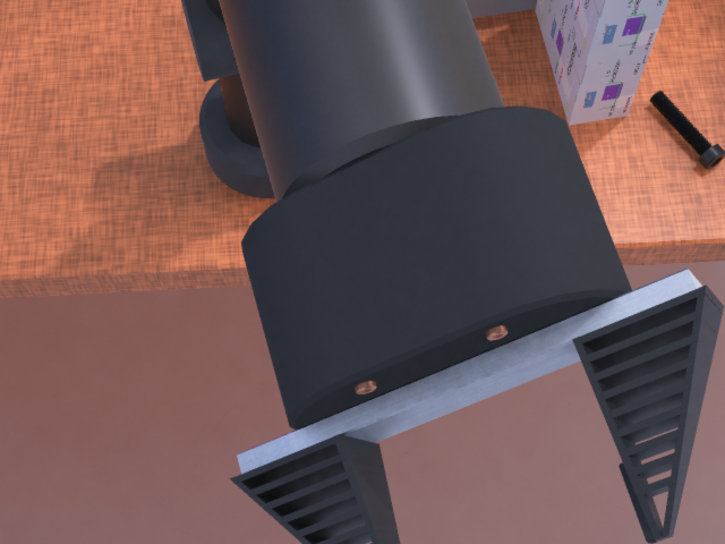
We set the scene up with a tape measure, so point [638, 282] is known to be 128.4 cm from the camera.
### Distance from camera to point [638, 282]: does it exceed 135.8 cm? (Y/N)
N

